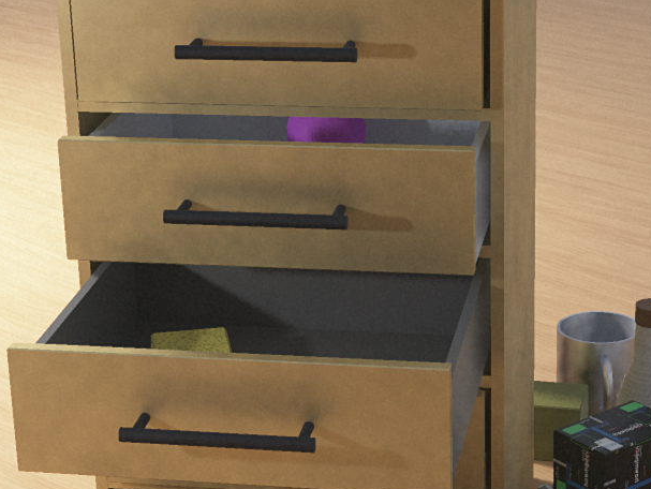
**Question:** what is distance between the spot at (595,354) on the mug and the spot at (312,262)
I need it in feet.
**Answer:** 2

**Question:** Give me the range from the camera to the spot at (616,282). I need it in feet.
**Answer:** 8

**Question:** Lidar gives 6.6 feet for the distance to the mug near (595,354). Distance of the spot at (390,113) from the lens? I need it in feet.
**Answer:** 5

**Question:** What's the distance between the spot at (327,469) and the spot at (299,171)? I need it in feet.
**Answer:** 0.8

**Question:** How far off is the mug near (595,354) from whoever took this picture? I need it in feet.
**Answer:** 6.6

